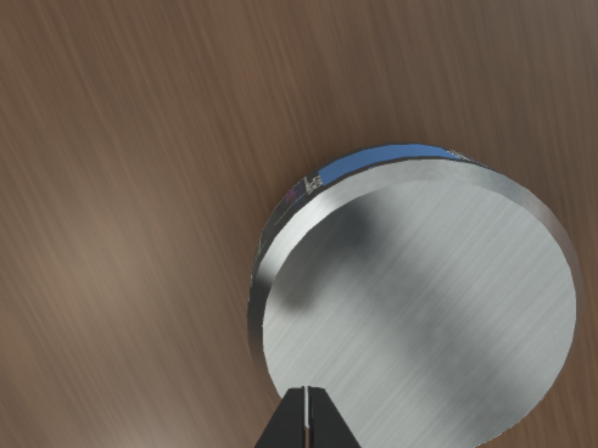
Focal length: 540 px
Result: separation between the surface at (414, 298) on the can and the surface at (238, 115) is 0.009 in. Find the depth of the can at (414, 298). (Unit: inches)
Roughly 5.1 in
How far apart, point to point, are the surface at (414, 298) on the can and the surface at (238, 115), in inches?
That 0.009 in doesn't fit this picture. I'd estimate 2.7 in.
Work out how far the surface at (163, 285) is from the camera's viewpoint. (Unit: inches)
Roughly 6.4 in
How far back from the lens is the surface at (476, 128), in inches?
Roughly 6 in
